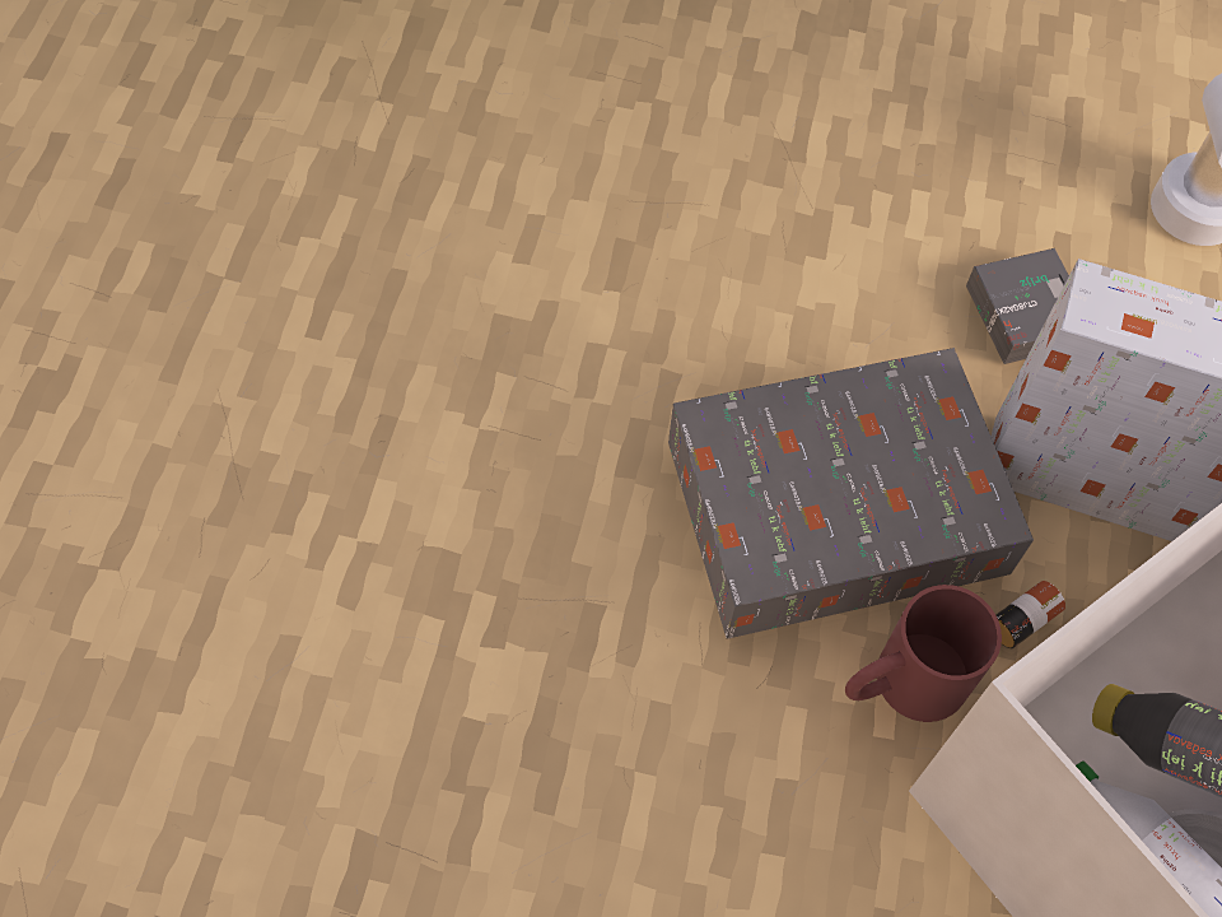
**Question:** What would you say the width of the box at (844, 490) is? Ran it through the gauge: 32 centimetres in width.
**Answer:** 32 centimetres wide.

